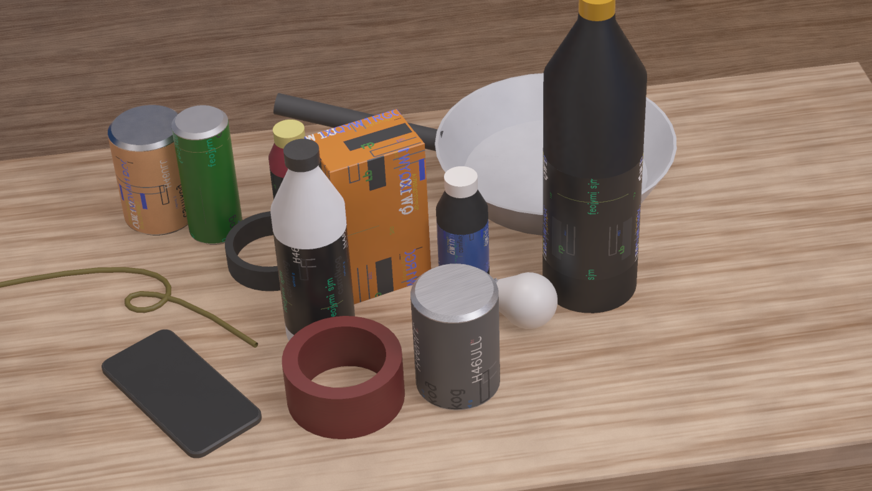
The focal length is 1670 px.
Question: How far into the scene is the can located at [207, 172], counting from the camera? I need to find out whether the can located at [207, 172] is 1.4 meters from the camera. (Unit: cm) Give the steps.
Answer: Real size: about 13.9 cm
Endpoints: (196, 106), (219, 244)
Size in the image = sqrt((219 - 196)^2 + (244 - 106)^2) = 140 px
Distance from the camera = focal length * real size / size in the image = 1670 * 13.9 / 140 = 165.8 cm
